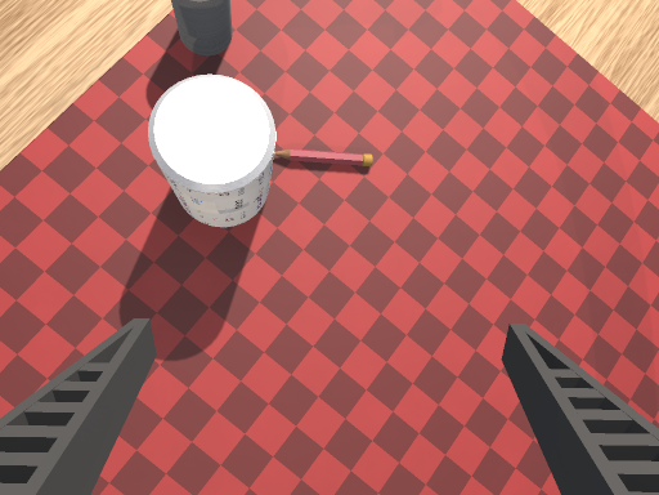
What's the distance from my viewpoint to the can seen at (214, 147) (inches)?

I'd estimate 10.9 inches.

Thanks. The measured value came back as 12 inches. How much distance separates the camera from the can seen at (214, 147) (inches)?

You said it's 12 inches.

